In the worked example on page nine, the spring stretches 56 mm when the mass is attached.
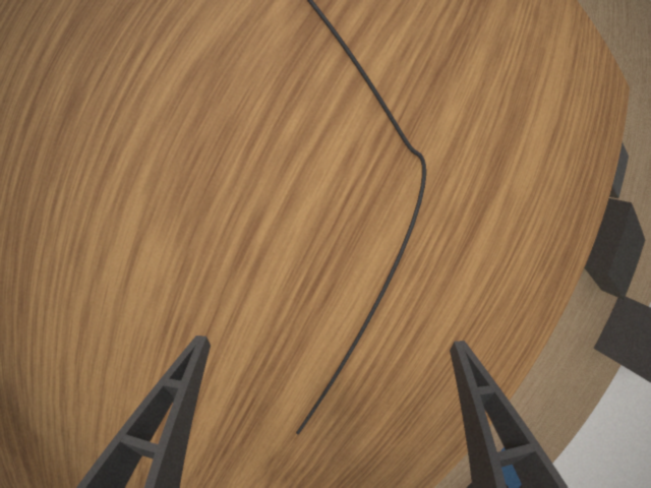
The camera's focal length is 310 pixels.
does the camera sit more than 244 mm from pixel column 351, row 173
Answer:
no
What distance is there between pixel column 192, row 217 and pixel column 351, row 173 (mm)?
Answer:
106 mm
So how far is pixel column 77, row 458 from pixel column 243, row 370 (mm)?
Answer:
243 mm
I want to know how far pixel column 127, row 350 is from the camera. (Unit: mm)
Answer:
188 mm
